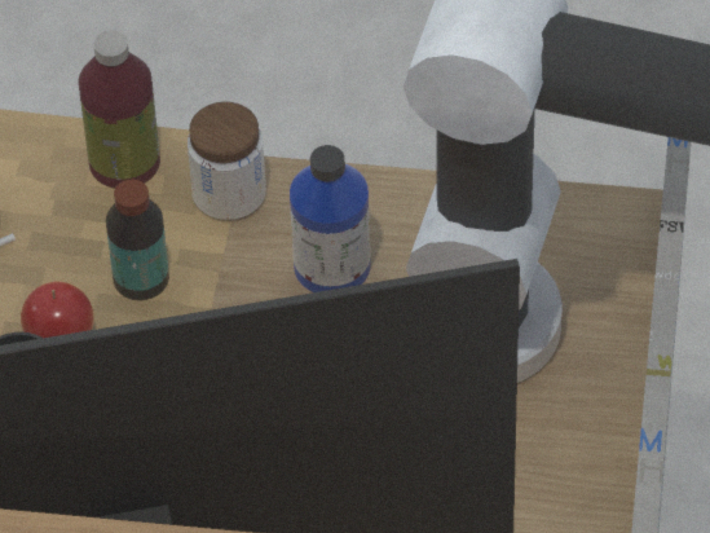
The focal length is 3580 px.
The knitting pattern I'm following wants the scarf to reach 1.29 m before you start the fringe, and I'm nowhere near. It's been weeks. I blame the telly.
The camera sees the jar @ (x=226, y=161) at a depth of 3.15 m.
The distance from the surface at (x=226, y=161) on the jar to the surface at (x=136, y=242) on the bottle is 0.12 m.
